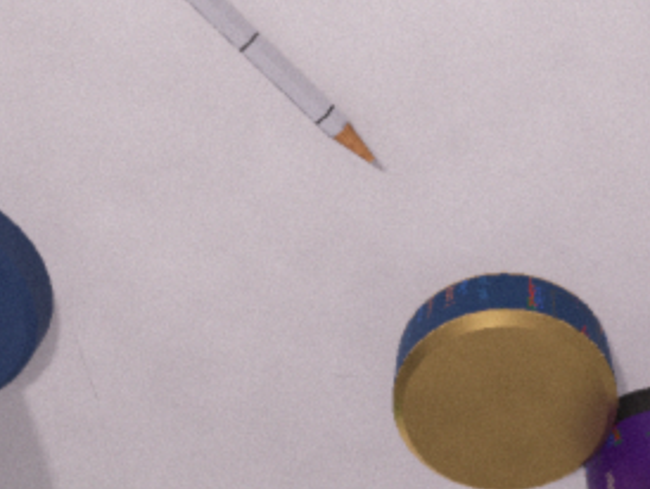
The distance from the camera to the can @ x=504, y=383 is 38.2 centimetres.
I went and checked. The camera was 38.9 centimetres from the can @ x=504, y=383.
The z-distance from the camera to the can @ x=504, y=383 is 38.9 centimetres.
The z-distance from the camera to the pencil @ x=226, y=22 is 36.3 centimetres.
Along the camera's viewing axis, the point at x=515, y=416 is 39.6 centimetres out.
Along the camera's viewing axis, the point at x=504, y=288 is 39.1 centimetres out.
